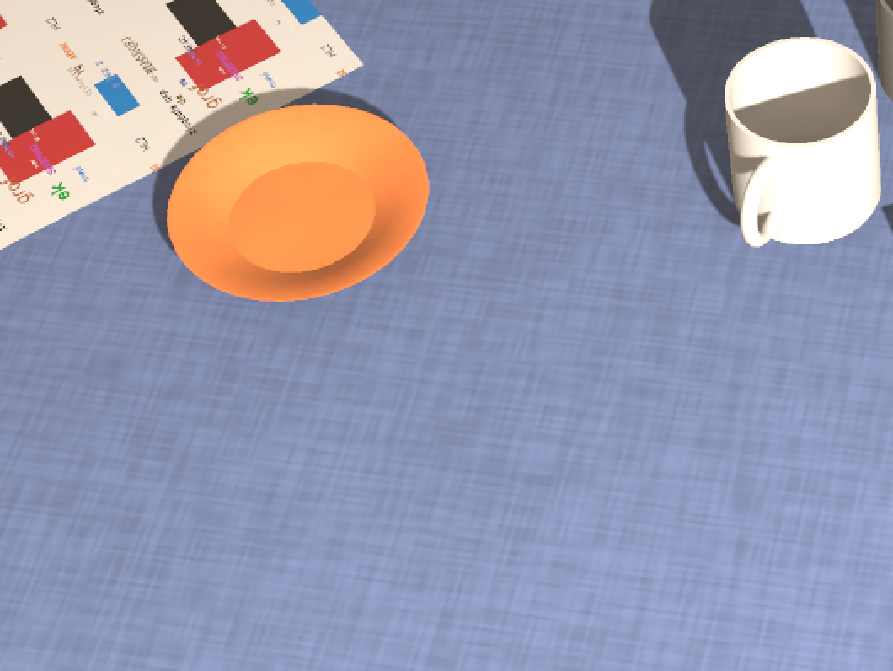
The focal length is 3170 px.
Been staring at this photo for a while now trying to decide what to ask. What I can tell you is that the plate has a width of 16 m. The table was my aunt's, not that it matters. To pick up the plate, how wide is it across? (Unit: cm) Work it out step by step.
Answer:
16 m can't be right, so I'll go by the picture.
Depth ≈ 195.9 cm
Endpoints: (174, 244), (422, 161)
Apparent size = √((422 - 174)² + (244 - 161)²) = 262 px
True size = depth · apparent size / focal length = 195.9 · 262 / 3170 = 16.2 cm
